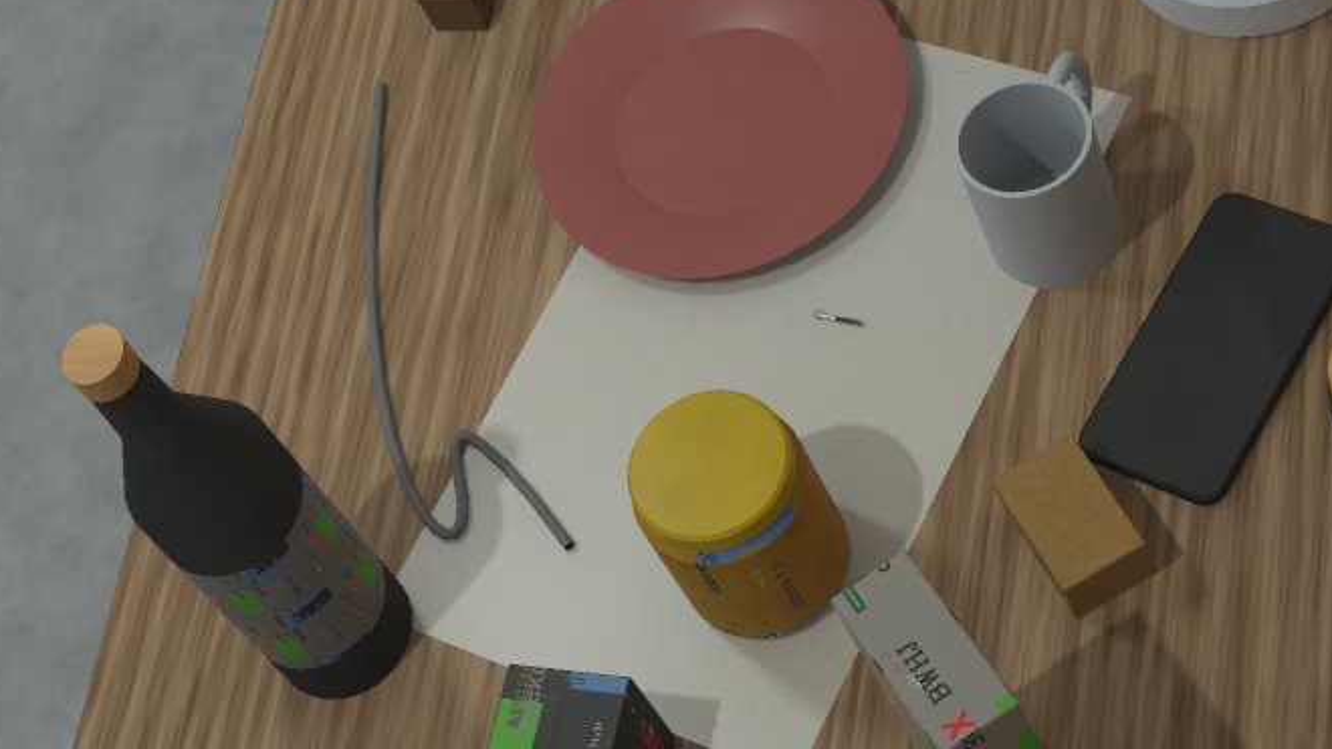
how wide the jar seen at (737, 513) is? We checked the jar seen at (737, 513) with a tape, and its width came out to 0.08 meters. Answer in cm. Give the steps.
Actual size = 8.0 cm, as given
There's nothing to calculate: the width is 8.0 cm.
